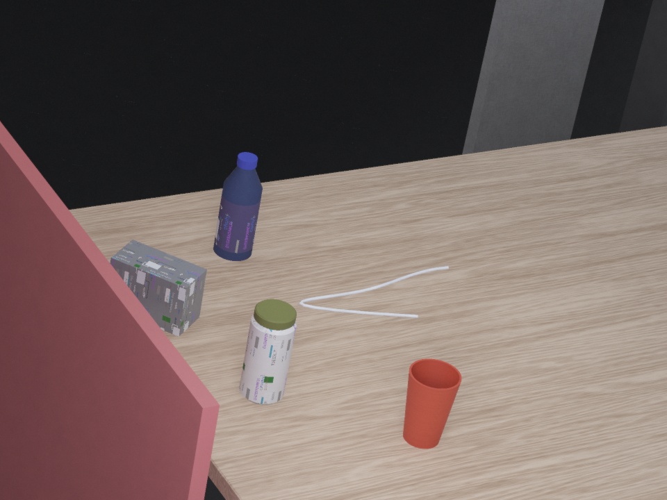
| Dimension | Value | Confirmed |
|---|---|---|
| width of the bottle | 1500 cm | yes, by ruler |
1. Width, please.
I think there's been a mix-up: it looks like 6 cm, not 1500 cm.
